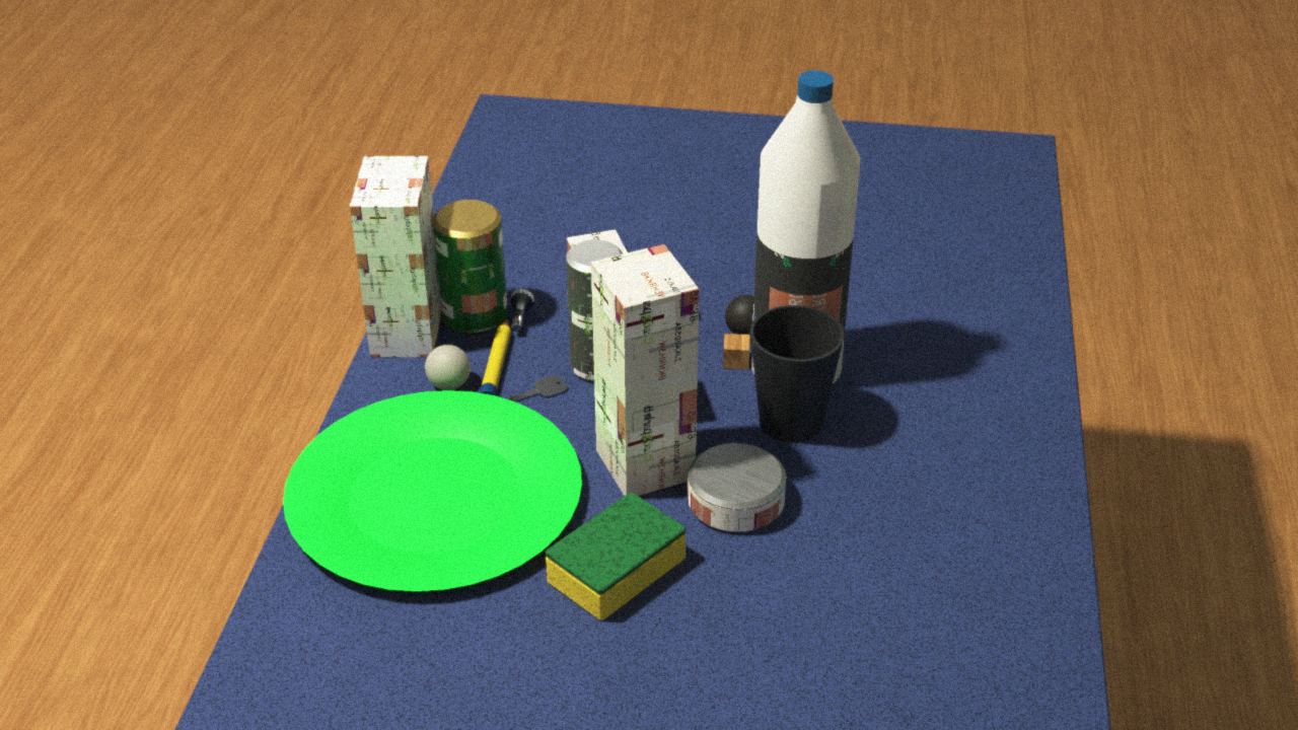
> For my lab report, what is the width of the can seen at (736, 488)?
roughly 0.08 metres
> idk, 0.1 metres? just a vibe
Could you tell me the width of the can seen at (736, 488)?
roughly 0.08 metres
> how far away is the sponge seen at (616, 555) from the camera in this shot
roughly 1.32 metres
